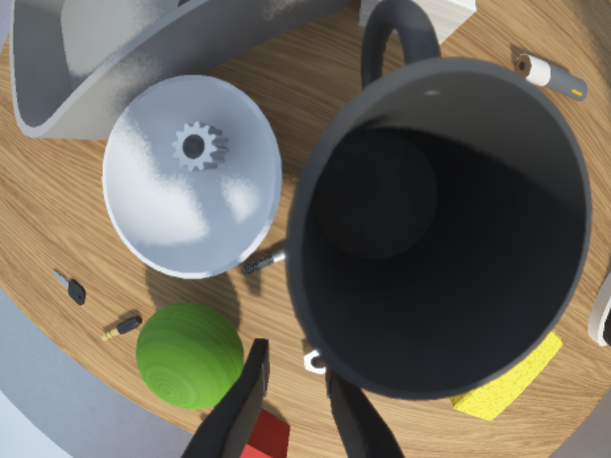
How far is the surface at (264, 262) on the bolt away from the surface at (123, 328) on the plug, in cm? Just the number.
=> 13.2
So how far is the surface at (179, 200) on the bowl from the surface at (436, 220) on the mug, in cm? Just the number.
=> 15
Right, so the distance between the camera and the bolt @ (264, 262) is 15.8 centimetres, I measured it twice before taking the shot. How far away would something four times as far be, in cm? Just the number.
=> 63.2
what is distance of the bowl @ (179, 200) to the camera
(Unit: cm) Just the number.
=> 15.6
